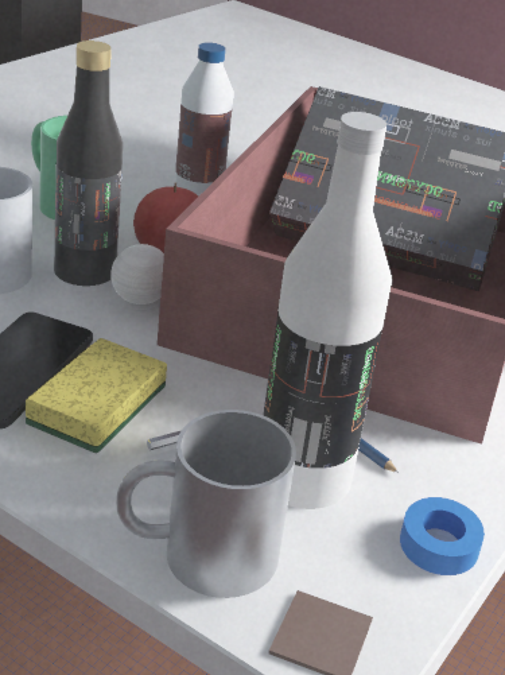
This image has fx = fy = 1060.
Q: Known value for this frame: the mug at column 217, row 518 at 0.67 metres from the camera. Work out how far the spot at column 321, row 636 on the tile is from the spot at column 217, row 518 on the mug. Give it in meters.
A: 0.1 metres
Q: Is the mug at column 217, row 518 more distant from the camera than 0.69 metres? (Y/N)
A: N
